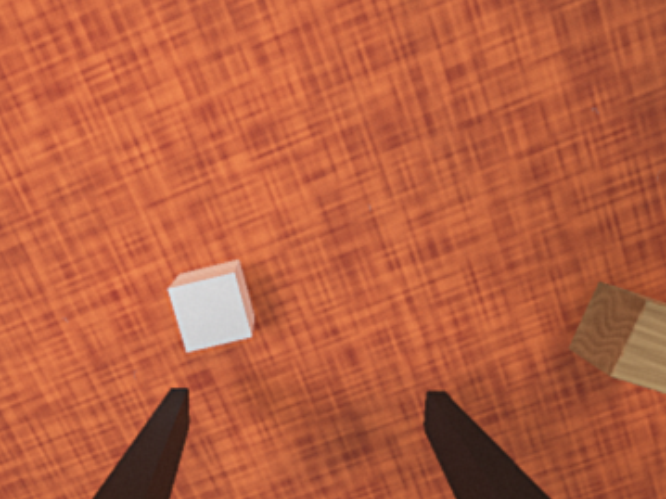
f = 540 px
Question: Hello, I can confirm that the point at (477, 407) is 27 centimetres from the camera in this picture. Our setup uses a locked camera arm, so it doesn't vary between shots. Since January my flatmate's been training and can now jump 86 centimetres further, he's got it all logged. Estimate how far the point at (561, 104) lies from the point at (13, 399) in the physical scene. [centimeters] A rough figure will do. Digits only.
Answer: 28

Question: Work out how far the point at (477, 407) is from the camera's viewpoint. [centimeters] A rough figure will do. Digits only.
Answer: 27

